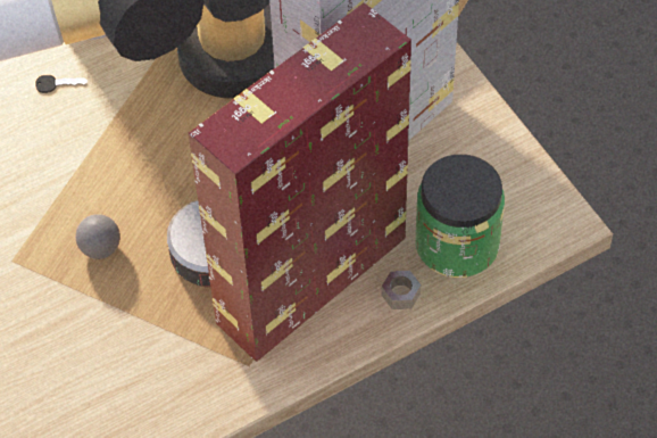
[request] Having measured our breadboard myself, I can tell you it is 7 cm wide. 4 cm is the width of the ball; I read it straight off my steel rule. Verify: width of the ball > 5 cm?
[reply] nope
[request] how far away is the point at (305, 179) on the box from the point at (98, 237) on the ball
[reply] 27 cm
